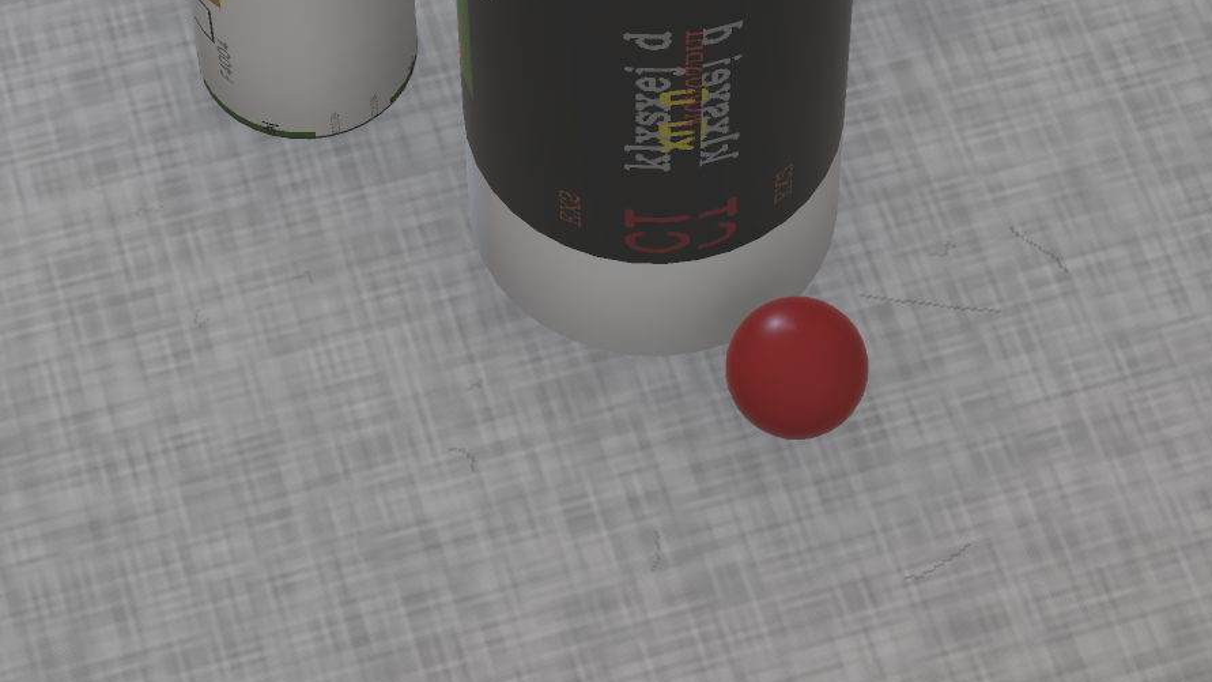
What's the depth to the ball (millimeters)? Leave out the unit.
956
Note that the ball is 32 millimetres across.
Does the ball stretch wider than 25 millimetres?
Yes.
